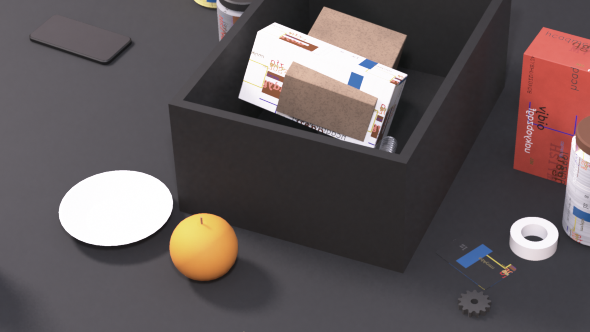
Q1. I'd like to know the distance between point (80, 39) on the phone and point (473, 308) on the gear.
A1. About 0.76 m, straight-line.

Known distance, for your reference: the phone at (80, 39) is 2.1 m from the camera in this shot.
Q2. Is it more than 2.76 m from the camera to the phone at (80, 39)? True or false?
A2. False.

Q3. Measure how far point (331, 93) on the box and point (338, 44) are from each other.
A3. 0.1 m

